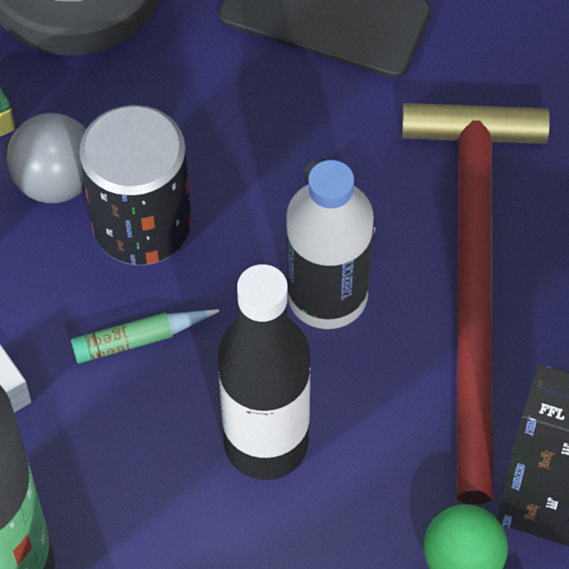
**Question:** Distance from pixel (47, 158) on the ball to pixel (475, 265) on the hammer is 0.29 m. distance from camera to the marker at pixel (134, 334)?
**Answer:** Roughly 1.33 m

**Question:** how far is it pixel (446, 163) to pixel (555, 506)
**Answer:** Roughly 0.29 m

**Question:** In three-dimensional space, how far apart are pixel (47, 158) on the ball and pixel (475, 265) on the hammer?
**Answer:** 0.29 m

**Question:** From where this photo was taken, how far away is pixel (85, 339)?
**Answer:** Roughly 1.33 m

